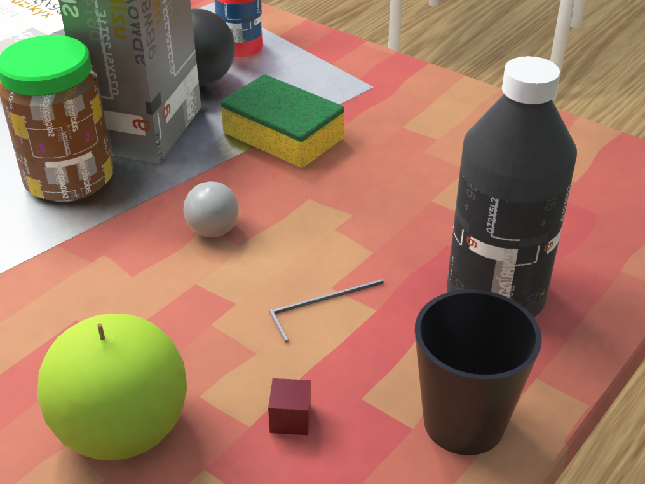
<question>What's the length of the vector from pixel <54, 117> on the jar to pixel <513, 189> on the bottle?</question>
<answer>About 0.325m.</answer>
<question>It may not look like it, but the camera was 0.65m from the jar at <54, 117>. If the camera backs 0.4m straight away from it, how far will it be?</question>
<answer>1.05m.</answer>
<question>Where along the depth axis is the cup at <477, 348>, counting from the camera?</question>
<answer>About 0.536m.</answer>
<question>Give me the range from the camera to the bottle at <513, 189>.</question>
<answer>About 0.534m.</answer>
